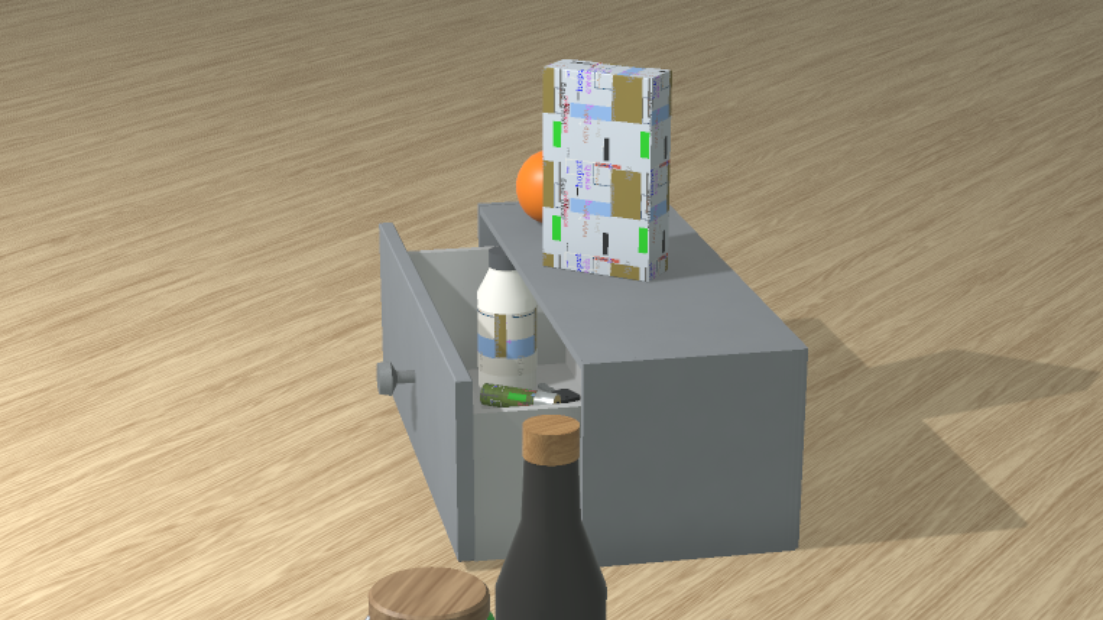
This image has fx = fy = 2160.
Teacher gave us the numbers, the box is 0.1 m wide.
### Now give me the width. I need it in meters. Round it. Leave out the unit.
0.1

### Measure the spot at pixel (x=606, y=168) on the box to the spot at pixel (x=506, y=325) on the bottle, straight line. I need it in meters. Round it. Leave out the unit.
0.2

